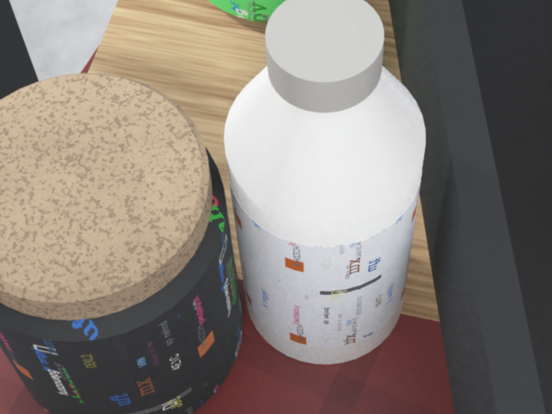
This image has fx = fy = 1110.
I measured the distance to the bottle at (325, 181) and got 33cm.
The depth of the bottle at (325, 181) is 33cm.
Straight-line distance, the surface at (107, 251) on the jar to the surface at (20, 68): 86cm.
